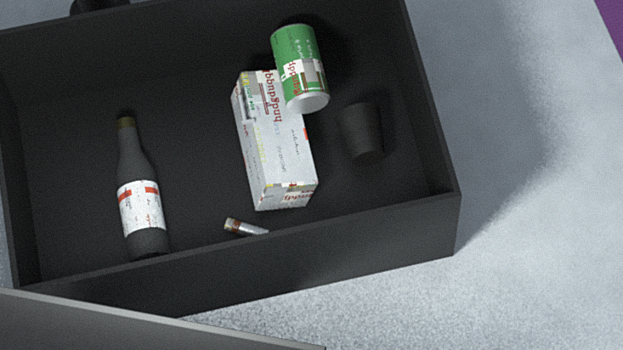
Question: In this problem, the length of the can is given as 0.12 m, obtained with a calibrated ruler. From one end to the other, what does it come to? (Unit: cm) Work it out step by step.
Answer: Actual span: about 12.0 cm (your figure)
Answer: 12.0 cm
